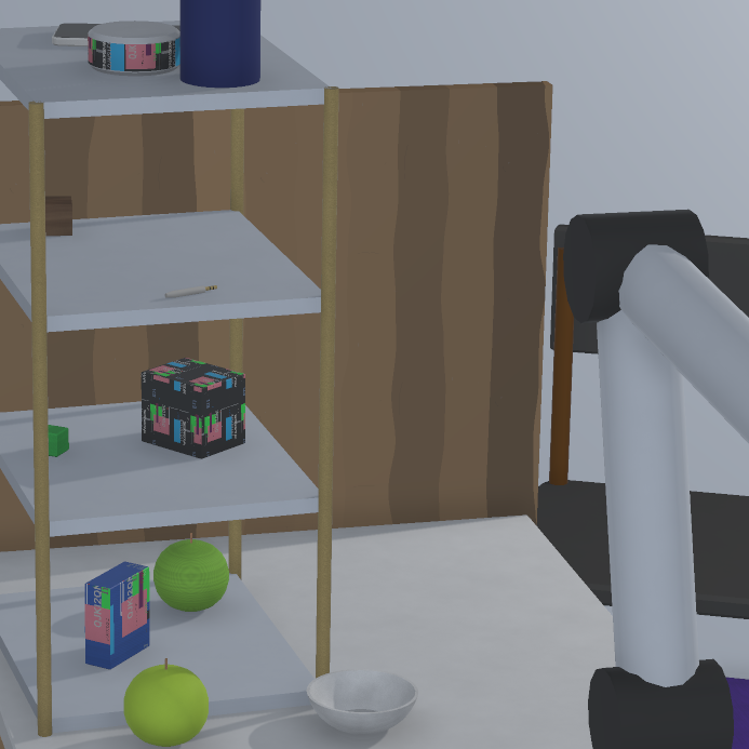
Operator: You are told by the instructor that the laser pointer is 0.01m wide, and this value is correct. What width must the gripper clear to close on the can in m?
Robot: 0.08m
